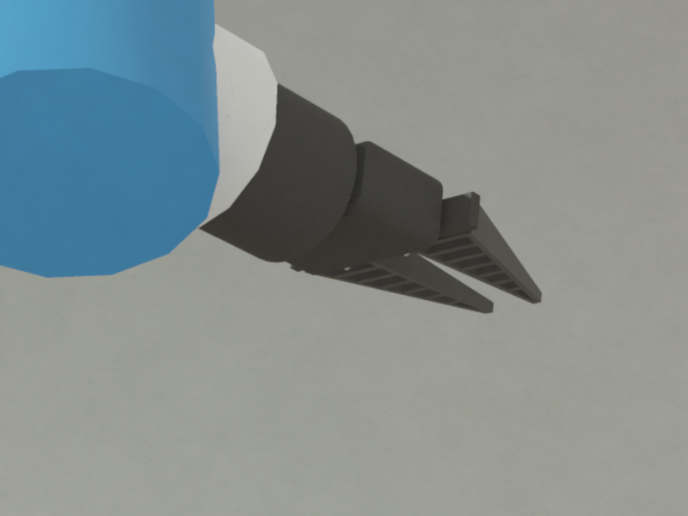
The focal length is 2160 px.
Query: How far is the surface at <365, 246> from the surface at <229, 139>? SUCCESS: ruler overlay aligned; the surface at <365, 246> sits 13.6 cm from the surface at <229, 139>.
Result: 13.6 cm
